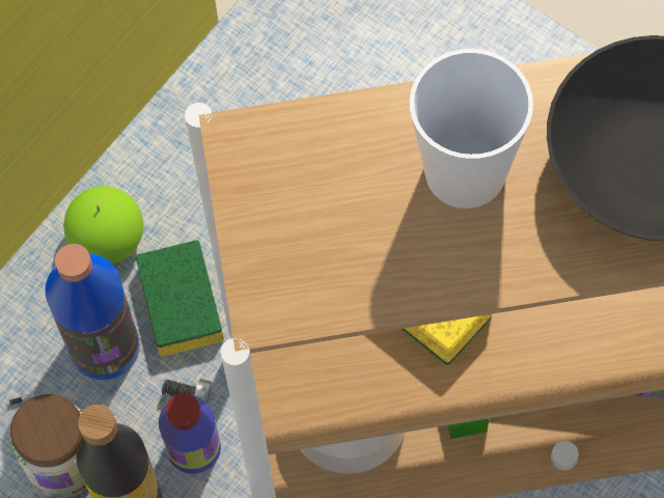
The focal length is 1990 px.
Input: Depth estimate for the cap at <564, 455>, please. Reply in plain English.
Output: 1.82 meters.
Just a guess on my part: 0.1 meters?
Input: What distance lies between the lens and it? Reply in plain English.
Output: Estimated at 1.82 meters.
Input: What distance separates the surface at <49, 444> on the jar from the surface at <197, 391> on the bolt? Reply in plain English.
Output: Straight line: 0.16 meters.
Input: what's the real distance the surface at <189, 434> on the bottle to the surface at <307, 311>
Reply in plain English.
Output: ~0.41 meters
